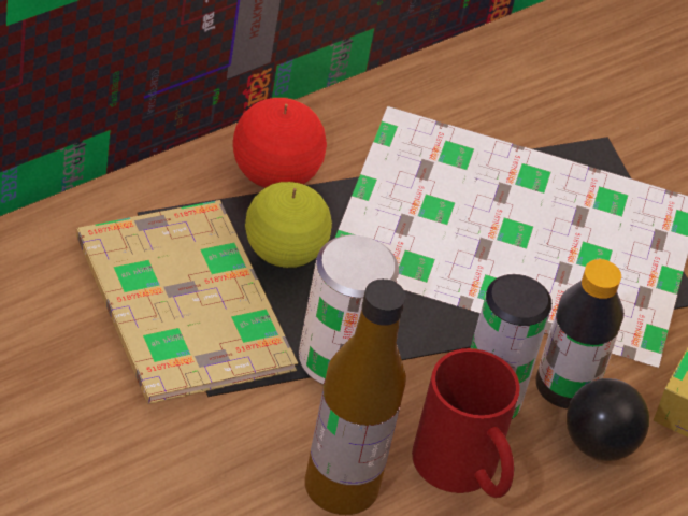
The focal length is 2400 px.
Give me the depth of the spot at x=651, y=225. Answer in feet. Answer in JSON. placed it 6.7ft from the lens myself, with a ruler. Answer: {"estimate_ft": 6.7}
